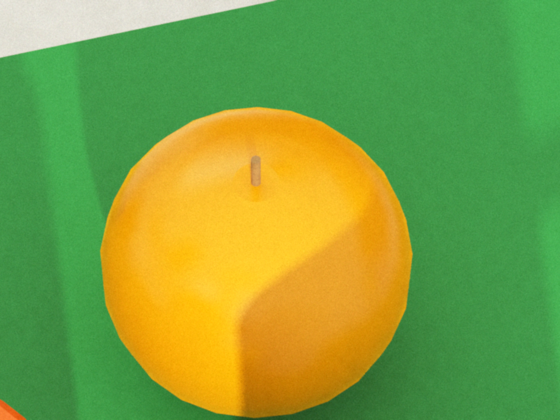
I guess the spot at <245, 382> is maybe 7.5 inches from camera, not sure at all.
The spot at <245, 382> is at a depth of 22.4 inches.
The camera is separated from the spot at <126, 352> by 24.7 inches.
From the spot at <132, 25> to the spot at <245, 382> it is 49.9 inches.
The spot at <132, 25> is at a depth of 71.6 inches.
